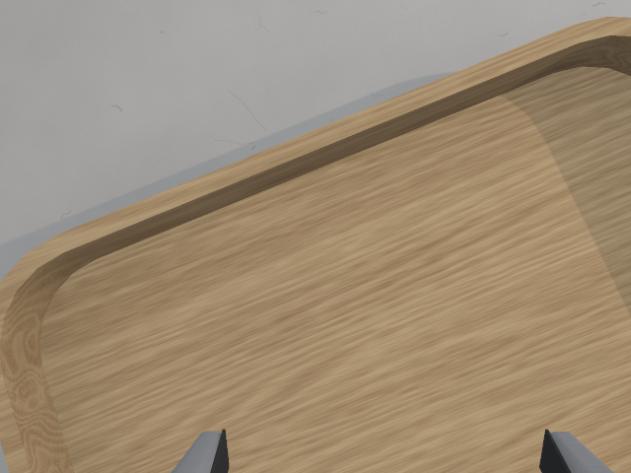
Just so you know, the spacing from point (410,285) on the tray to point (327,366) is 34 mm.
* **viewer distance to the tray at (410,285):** 157 mm
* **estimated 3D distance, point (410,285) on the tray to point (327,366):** 34 mm
